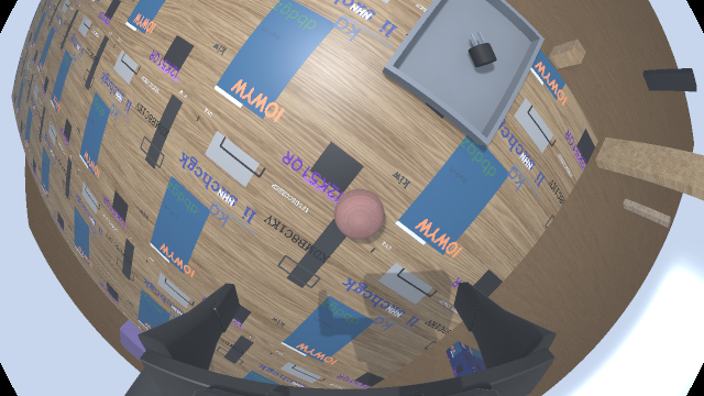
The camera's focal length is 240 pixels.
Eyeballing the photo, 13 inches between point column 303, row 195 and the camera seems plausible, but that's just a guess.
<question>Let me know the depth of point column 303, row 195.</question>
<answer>About 11.6 inches.</answer>
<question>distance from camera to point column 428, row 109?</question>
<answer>About 10.5 inches.</answer>
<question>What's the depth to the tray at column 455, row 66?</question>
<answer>Roughly 9.8 inches.</answer>
